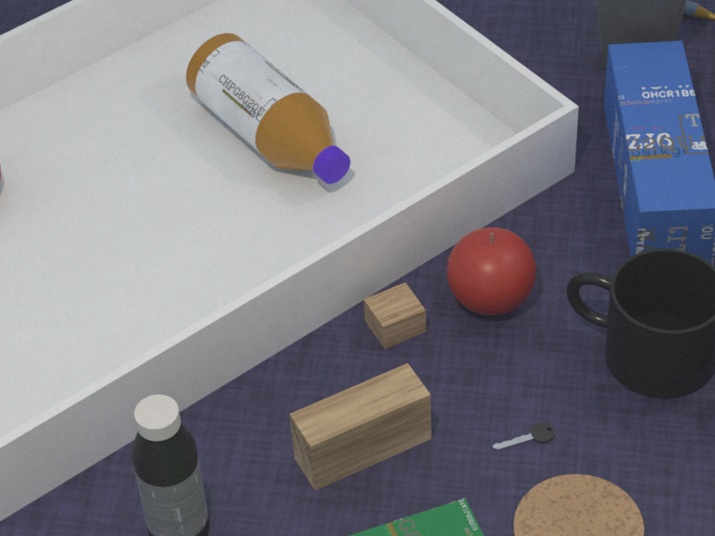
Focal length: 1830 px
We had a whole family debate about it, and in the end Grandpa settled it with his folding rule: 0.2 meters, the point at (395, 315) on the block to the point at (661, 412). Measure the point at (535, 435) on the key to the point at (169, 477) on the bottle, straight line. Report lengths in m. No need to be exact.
0.3 meters
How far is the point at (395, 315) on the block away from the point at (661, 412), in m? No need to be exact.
It comes to 0.2 meters.
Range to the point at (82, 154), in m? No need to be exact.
The depth is 1.5 meters.
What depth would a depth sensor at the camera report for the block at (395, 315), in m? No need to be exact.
1.3 meters.
